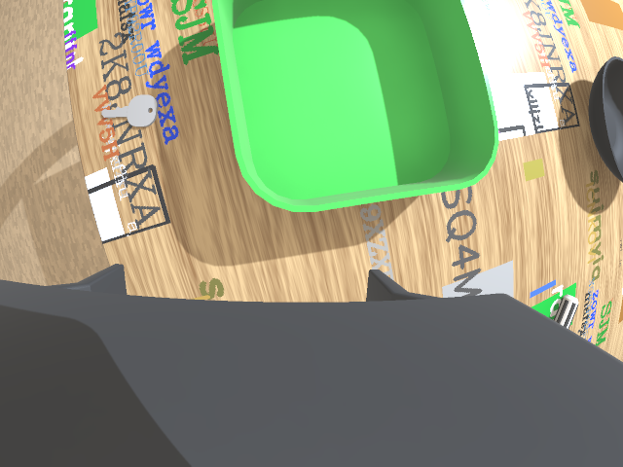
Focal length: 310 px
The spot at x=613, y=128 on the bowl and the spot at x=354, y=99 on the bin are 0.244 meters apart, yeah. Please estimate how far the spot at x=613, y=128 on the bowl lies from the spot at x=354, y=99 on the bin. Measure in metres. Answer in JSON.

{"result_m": 0.244}

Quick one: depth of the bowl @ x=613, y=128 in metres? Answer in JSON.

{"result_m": 0.171}

